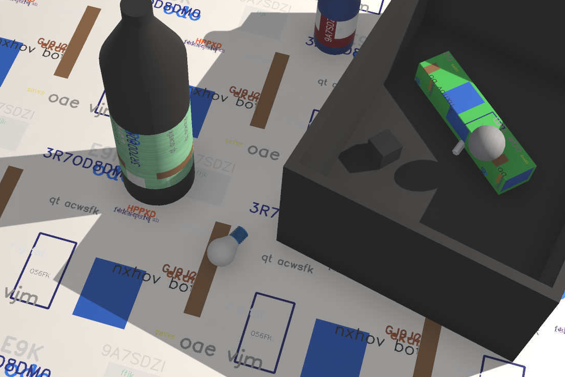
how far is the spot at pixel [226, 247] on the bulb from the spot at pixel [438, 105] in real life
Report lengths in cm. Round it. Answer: 34cm
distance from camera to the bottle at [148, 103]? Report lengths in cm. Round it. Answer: 93cm
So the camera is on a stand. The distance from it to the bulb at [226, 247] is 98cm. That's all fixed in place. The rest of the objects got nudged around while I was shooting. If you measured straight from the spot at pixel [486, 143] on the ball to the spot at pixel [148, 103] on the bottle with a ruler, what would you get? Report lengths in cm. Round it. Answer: 37cm
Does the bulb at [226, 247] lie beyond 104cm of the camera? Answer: no
